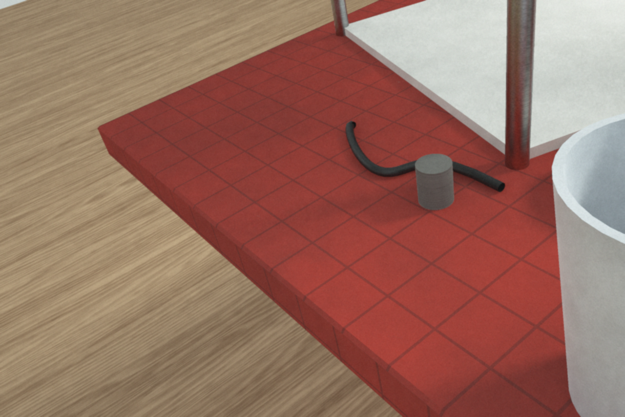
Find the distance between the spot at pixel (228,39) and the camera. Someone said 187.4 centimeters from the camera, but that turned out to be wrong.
255.4 centimeters
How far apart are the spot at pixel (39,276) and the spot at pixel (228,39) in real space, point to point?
149 centimeters
